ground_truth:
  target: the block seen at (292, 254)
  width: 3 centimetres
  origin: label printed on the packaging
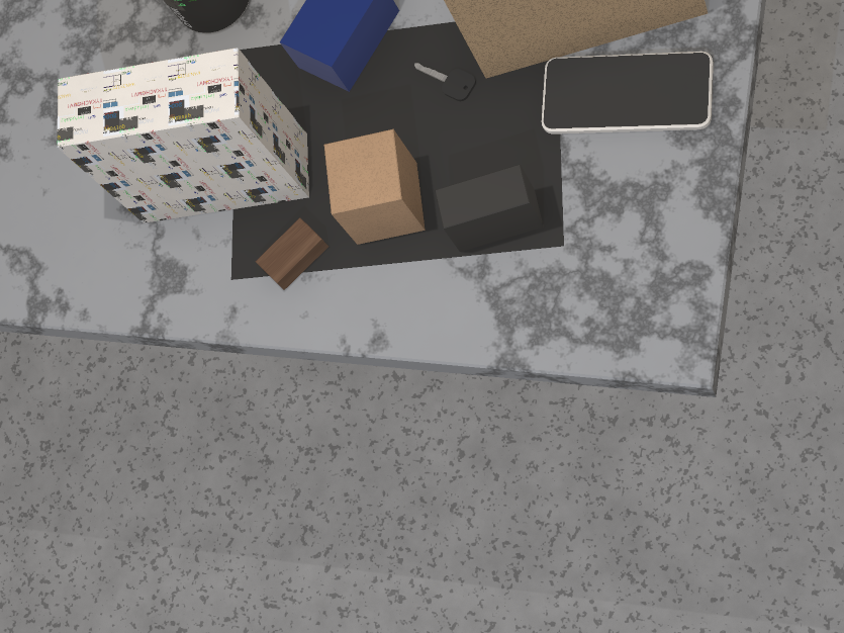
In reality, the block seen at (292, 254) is 3 centimetres wide.
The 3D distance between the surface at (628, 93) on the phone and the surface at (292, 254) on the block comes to 28 centimetres.
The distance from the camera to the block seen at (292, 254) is 137 centimetres.
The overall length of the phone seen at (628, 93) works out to 13 centimetres.
